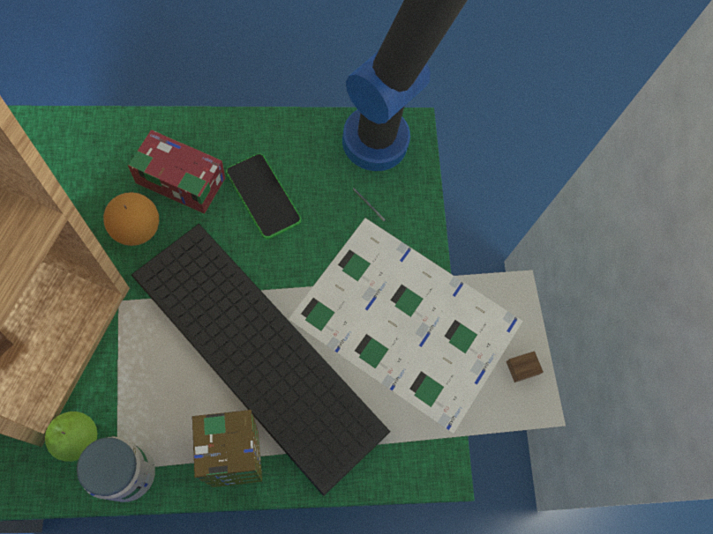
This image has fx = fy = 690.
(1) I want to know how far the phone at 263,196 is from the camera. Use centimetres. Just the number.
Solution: 110.8
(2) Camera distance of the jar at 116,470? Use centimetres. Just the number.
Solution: 83
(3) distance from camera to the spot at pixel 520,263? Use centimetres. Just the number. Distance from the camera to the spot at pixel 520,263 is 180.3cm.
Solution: 180.3
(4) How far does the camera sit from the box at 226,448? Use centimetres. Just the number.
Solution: 76.6
